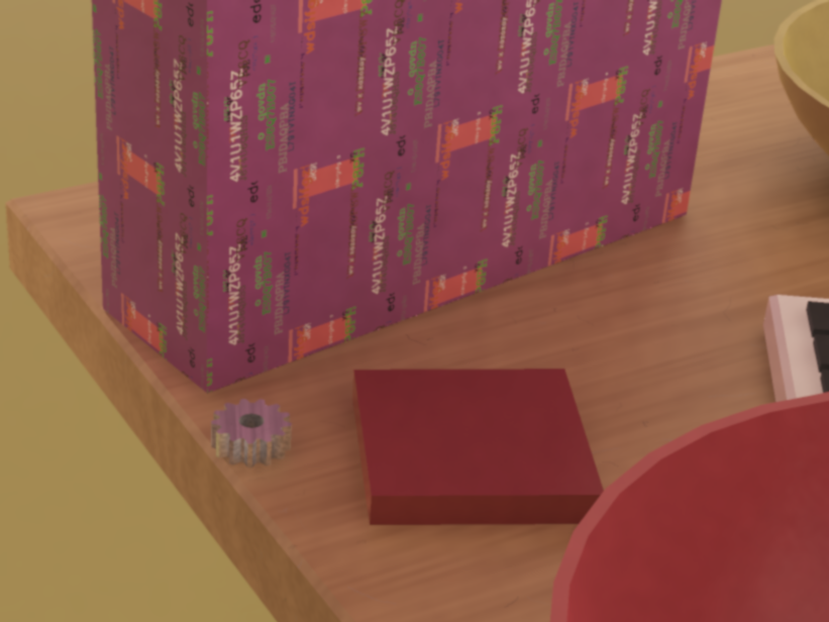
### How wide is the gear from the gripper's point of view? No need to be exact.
2 cm wide.

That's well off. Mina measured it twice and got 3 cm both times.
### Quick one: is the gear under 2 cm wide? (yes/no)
No

